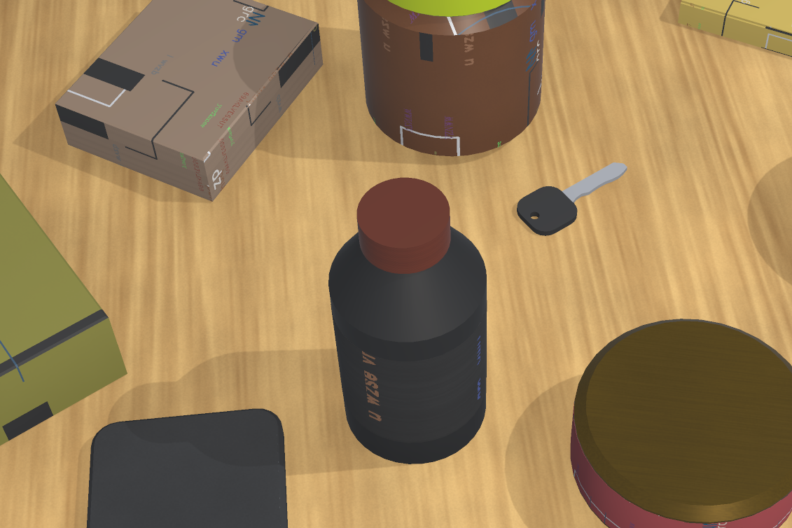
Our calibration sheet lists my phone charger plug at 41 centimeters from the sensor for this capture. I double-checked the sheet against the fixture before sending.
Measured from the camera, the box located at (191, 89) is 62.4 centimeters away.
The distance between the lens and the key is 61.3 centimeters.
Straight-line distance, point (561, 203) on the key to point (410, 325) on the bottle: 15.6 centimeters.
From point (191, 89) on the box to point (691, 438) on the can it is 26.6 centimeters.
